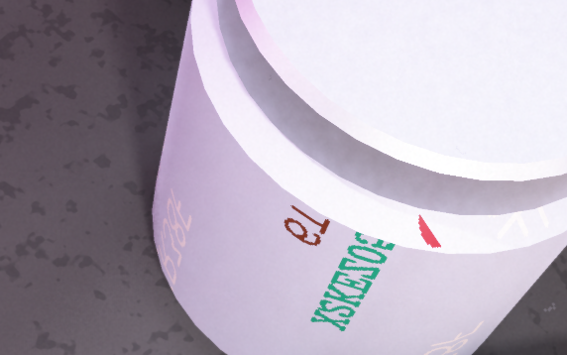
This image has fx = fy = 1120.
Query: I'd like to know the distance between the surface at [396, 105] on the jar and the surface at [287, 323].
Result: about 6 centimetres
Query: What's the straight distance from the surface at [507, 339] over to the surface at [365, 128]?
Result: about 11 centimetres
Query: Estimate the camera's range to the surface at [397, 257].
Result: about 19 centimetres
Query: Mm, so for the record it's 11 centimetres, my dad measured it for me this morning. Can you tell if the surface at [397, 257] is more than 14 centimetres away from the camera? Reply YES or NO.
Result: NO
